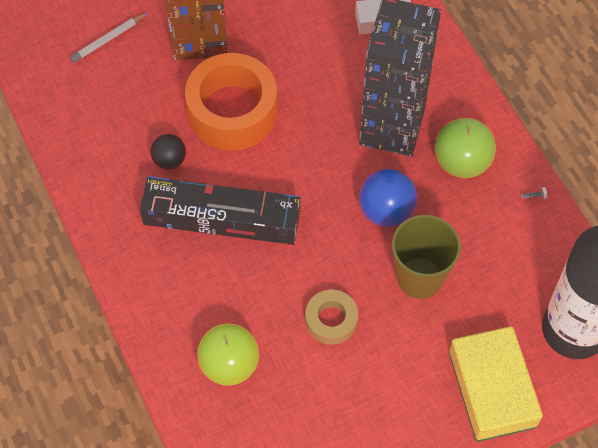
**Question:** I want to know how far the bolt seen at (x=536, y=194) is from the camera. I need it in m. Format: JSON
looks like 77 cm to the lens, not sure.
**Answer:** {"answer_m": 1.55}

